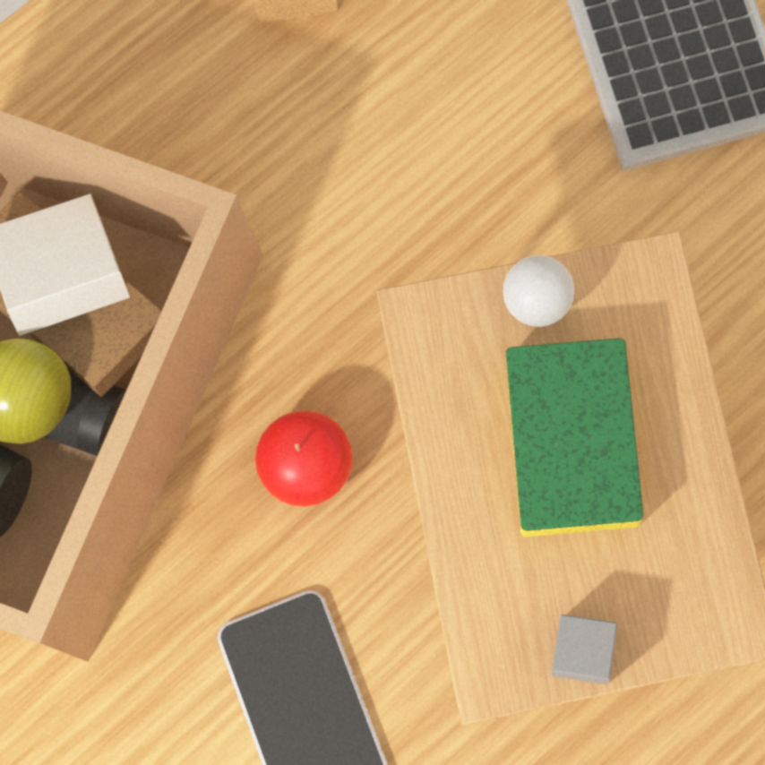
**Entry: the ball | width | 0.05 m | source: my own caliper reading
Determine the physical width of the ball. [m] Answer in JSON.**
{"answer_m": 0.05}

